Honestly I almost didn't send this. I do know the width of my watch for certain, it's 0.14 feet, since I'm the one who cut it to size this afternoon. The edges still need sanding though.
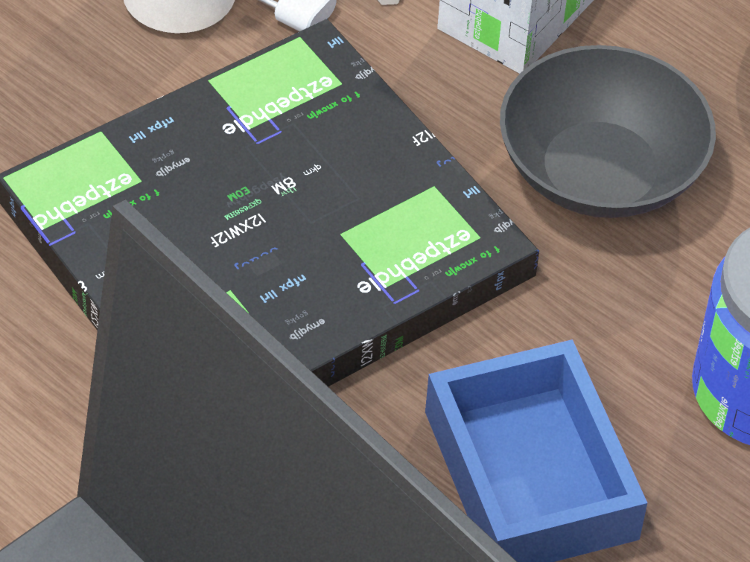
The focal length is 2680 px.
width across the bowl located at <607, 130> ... 0.4 feet
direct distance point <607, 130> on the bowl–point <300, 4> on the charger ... 0.7 feet
